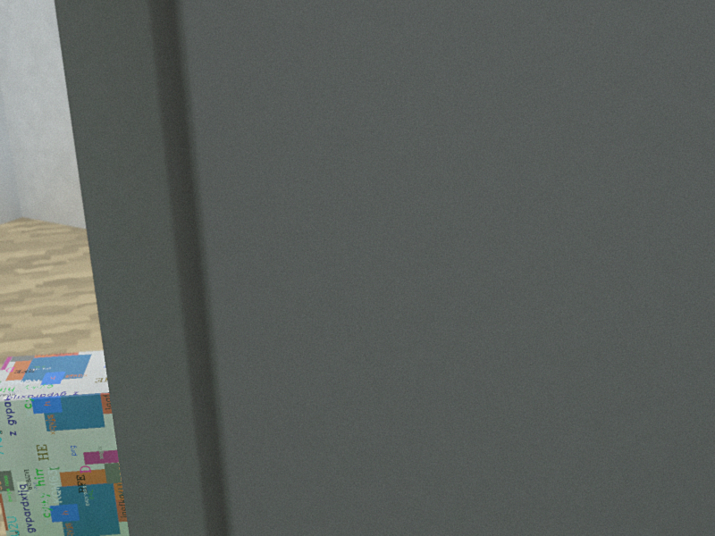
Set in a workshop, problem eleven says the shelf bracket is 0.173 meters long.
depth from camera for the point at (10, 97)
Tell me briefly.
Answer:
Close to 4.549 meters.
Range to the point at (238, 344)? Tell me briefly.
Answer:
Roughly 0.146 meters.
